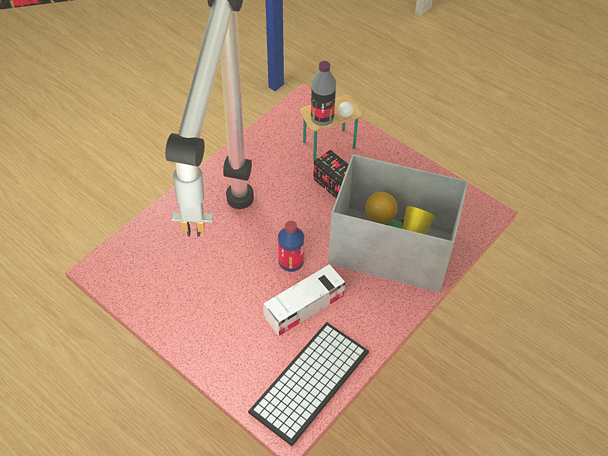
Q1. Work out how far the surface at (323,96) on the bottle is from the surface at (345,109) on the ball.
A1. About 0.1 m apart.

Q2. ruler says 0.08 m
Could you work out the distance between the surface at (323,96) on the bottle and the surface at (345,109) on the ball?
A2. I get 0.08 m.

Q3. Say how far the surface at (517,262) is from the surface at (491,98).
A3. I get 0.68 m.

